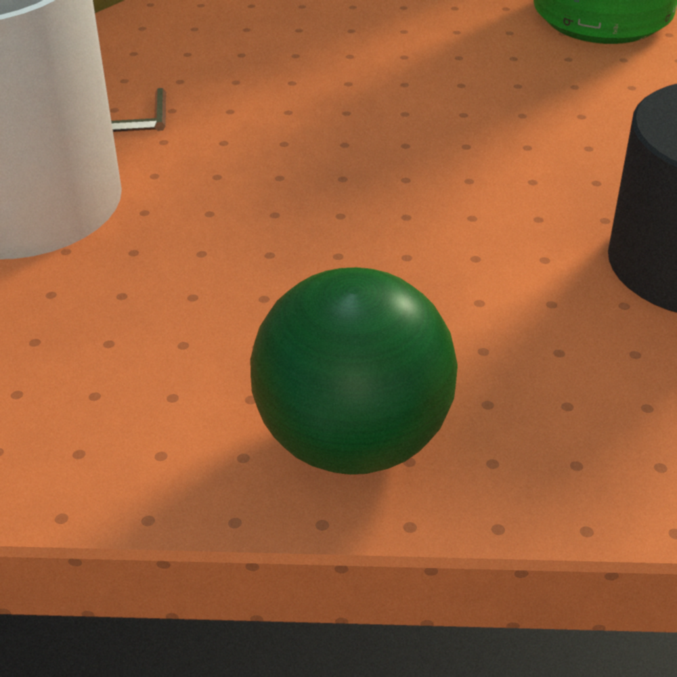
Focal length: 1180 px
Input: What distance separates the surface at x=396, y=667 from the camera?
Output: 120.2 cm
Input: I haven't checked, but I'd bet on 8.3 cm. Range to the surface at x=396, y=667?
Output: 120.2 cm
